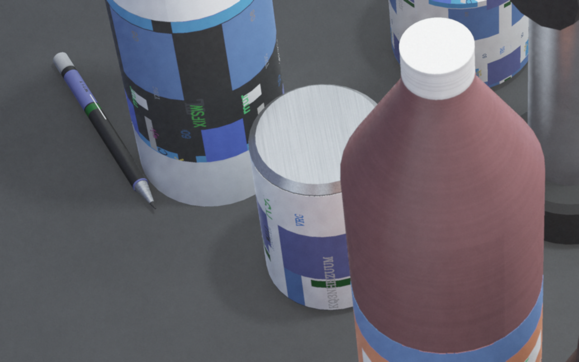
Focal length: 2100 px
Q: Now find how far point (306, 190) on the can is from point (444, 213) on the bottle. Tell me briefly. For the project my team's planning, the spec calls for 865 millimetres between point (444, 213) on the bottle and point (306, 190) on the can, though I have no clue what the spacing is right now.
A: My estimate is 200 millimetres.
